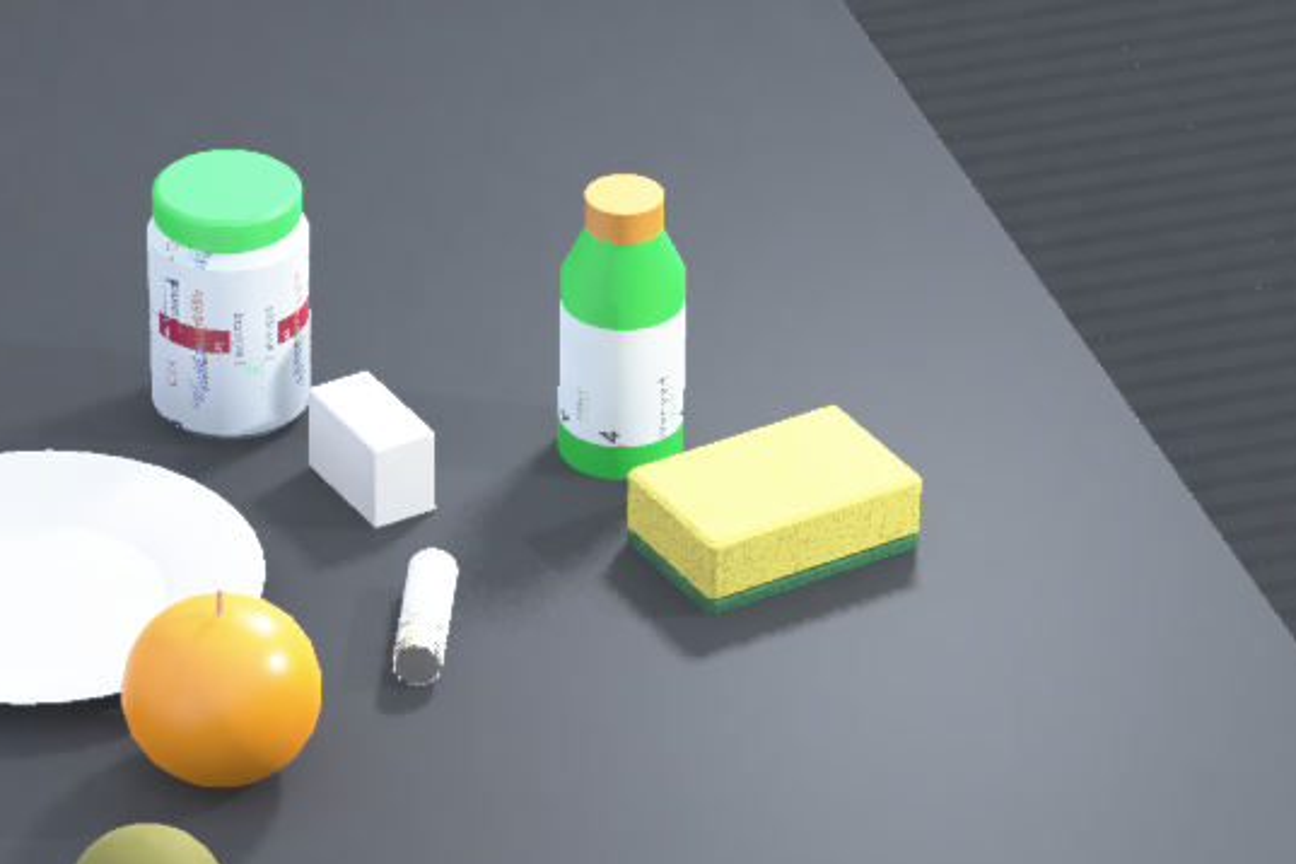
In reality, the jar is 0.06 m wide.
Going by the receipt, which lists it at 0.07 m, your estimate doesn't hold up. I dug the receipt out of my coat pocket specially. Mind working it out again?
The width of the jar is 0.07 m.
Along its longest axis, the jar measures 0.13 m.
